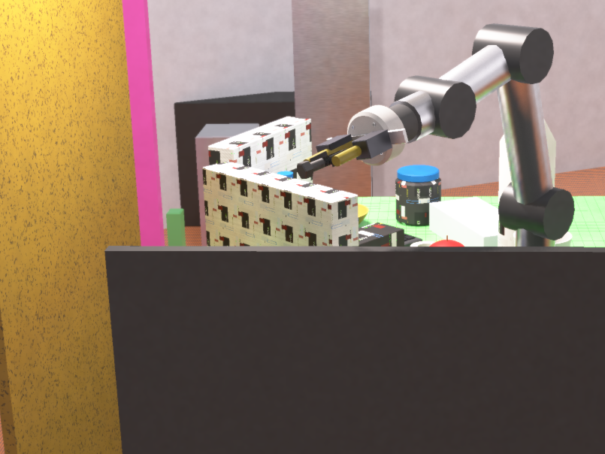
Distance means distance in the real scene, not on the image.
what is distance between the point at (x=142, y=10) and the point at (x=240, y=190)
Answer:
~1.73 meters
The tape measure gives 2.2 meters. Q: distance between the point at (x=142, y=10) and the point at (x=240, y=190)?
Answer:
2.2 meters
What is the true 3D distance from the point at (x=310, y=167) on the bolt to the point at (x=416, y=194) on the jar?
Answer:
~1.13 meters
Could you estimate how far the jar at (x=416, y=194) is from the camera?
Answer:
~2.87 meters
